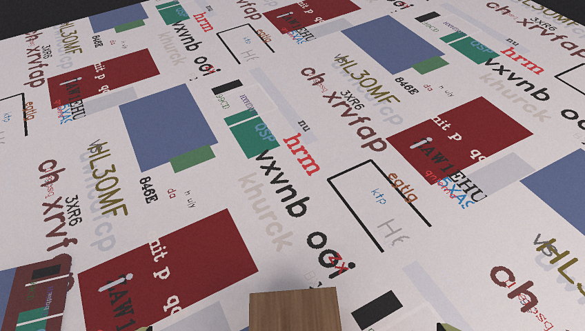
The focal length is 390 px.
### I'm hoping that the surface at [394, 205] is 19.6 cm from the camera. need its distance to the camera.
29.1 cm

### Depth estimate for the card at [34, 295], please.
25.8 cm

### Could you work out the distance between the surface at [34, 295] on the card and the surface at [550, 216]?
36.2 cm

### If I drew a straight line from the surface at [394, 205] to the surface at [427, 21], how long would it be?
27.5 cm

